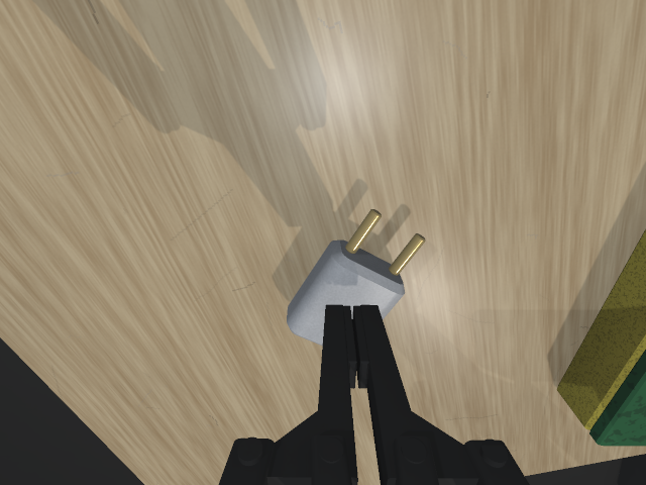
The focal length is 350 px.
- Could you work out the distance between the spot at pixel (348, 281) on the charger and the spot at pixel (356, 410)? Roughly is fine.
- The 3D distance between the spot at pixel (348, 281) on the charger and the spot at pixel (356, 410) comes to 10 cm.
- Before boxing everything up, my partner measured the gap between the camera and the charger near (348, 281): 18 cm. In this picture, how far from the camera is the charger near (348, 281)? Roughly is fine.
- The distance from the camera to the charger near (348, 281) is 18 cm.
